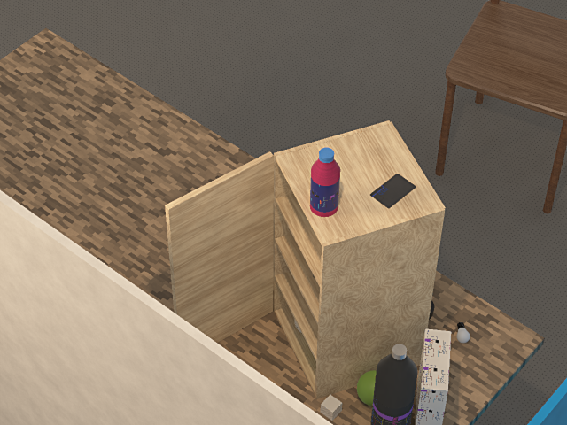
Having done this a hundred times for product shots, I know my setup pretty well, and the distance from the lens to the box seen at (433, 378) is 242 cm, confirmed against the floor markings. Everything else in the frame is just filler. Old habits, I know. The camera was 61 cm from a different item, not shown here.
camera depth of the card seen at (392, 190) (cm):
233
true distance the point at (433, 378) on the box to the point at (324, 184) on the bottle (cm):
43
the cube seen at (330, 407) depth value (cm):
255
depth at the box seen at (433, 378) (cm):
242
